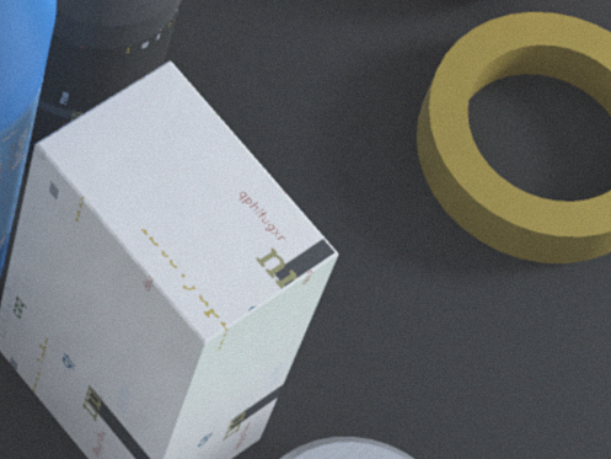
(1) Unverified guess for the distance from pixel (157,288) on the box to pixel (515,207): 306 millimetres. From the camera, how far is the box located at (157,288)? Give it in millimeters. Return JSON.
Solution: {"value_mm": 1004}
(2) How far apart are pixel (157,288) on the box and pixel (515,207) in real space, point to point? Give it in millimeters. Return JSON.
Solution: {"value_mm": 247}
